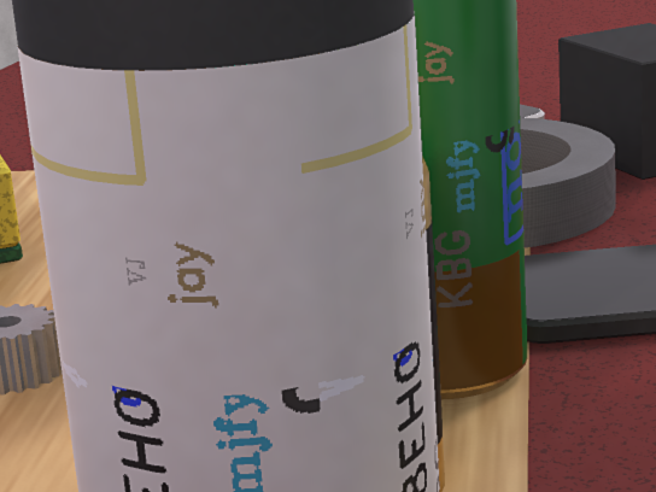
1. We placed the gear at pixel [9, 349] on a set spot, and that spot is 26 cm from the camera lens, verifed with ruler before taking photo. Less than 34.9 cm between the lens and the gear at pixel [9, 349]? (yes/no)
Yes
